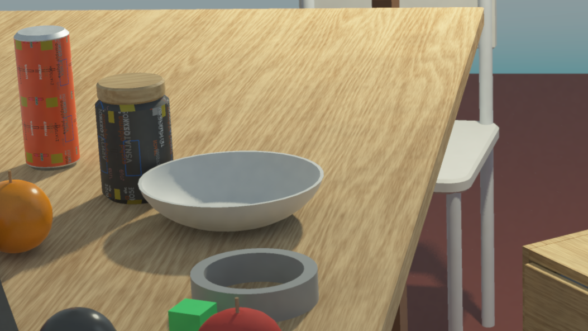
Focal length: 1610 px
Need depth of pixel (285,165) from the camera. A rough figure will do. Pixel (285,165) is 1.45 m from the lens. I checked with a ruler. 1.45 m
